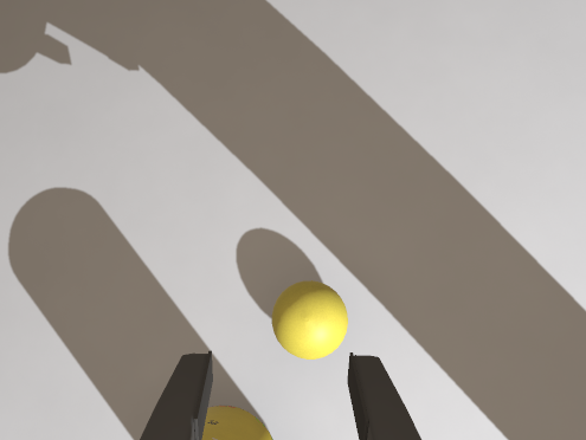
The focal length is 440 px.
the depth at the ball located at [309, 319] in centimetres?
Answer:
22.9
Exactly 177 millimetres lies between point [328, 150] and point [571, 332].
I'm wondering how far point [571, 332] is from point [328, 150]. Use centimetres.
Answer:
17.7
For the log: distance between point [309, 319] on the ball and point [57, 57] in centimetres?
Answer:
28.2
